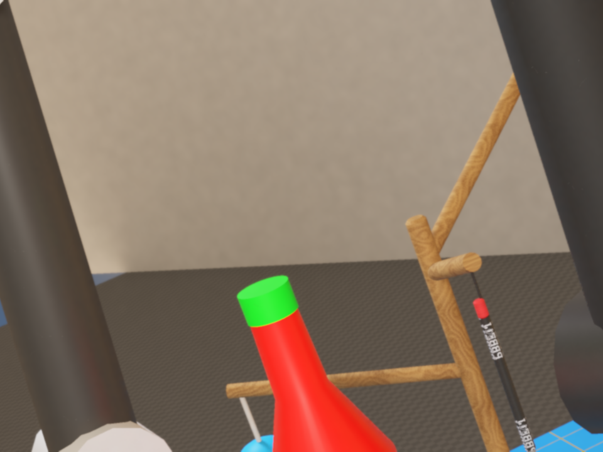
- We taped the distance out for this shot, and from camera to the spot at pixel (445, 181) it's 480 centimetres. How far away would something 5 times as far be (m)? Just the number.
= 24
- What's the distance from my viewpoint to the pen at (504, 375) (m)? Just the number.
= 1.182
